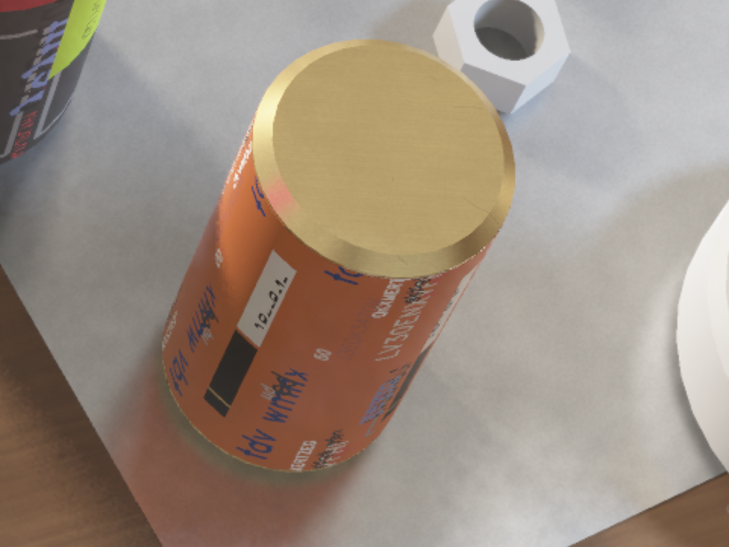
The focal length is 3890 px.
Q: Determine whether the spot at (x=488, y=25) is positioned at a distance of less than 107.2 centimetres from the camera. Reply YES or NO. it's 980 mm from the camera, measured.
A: YES
